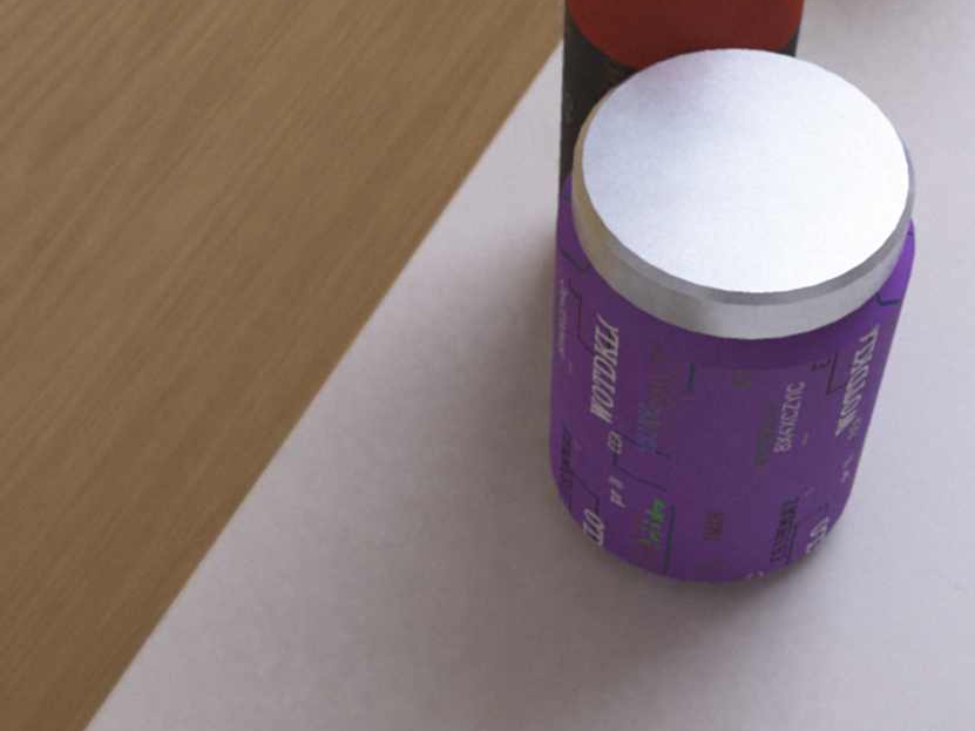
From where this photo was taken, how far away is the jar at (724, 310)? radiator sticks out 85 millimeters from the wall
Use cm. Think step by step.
Actual size ~ 7.7 cm
Edge pixels: (554, 310), (896, 321)
Size in the image = sqrt((896 - 554)**2 + (321 - 310)**2) = 342 px
Focal length ~ 1920 px
Depth = focal length * actual size / size in the image = 1920 * 7.7 / 342 = 43.2 cm
